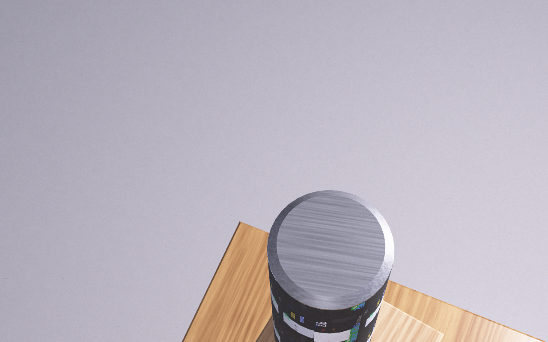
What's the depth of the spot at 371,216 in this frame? Estimated at 371 millimeters.
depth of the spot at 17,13 I'd say 1660 millimeters.
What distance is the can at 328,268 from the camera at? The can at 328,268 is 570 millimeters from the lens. No need to estimate: it's 570 millimeters.
